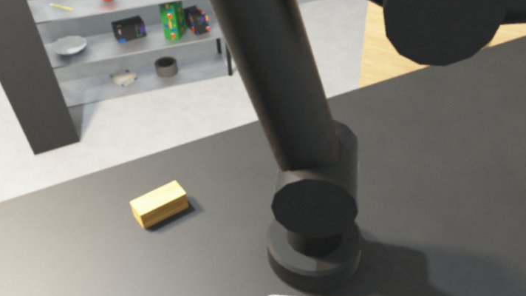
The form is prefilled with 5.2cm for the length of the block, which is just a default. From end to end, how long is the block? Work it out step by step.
Distance ~ 64.7 cm
Opposite edges: (135, 216), (184, 191)
Span in the image = sqrt((184 - 135)**2 + (216 - 191)**2) = 55 px
Focal length ~ 530 px
Physical span = distance * span in the image / focal length = 64.7 * 55 / 530 = 6.7 cm
